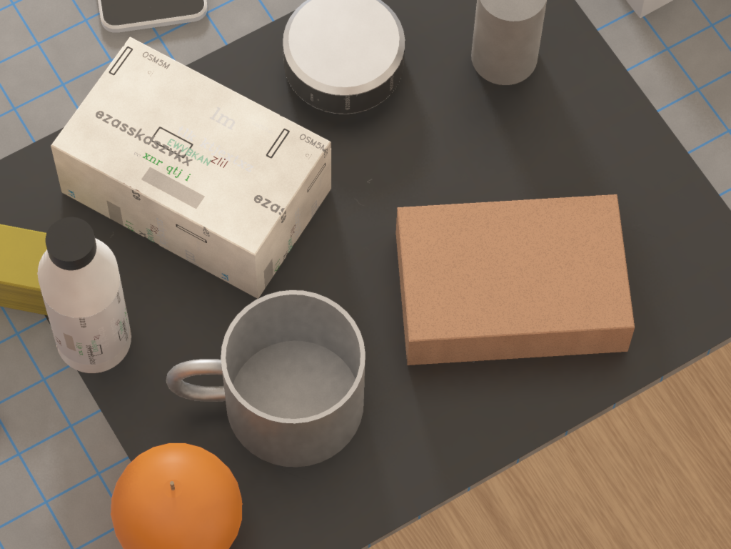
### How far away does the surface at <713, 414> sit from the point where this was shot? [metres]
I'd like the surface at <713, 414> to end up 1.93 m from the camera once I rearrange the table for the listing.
2.45

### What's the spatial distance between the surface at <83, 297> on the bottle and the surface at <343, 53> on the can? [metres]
0.28

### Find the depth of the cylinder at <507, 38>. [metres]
1.58

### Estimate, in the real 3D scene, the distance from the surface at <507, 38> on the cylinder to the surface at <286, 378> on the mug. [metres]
0.28

